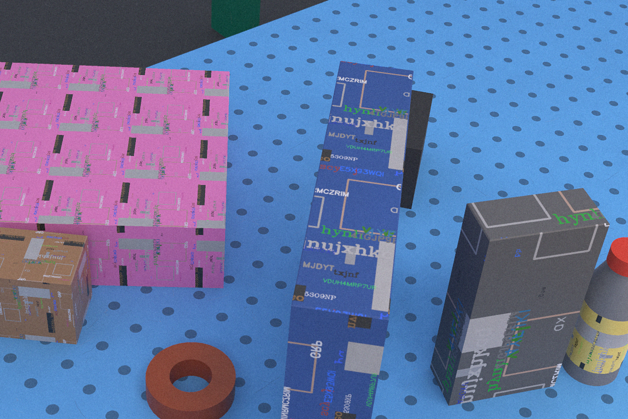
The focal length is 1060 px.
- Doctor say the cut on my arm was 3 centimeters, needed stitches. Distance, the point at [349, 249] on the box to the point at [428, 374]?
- 23.1 centimeters
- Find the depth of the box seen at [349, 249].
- 65 centimeters
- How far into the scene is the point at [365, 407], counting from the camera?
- 66 centimeters
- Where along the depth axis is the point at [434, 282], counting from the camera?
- 92.4 centimeters
